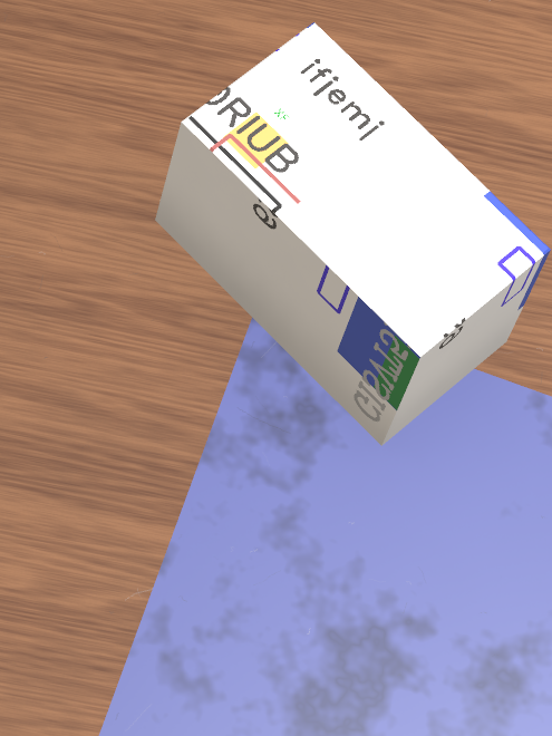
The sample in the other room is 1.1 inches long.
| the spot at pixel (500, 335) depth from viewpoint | 49.4 inches |
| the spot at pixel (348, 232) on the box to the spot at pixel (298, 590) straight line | 5.1 inches |
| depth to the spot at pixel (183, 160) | 48.2 inches |
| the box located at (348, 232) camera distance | 47.2 inches |
